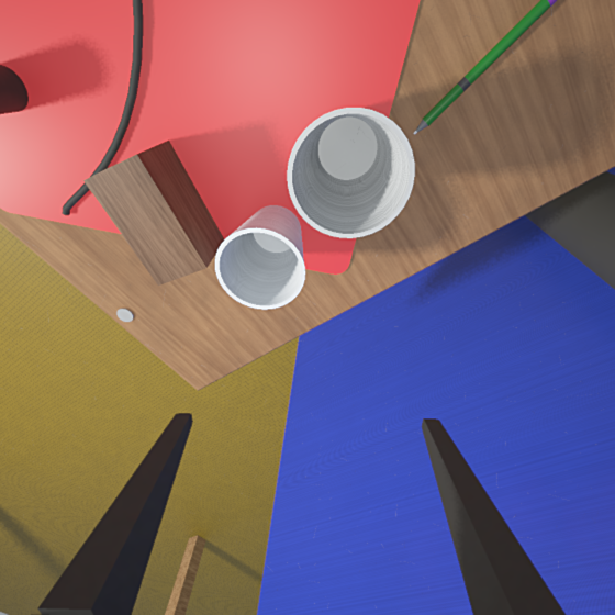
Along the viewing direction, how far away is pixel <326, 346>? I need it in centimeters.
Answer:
73
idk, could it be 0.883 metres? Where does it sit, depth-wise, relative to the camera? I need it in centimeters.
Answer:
73
